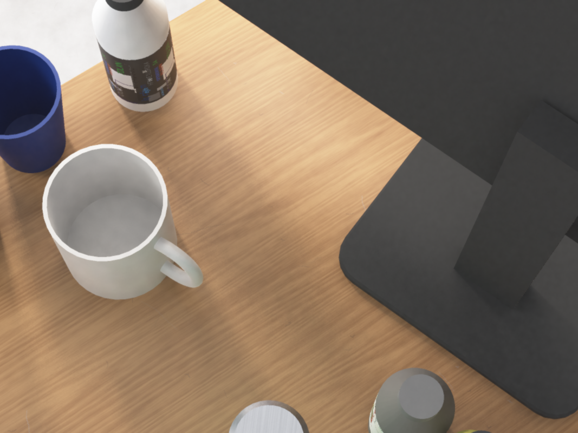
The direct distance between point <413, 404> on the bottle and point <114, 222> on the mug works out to 29.6 centimetres.
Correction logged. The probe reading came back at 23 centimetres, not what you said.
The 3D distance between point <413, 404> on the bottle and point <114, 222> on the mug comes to 23 centimetres.
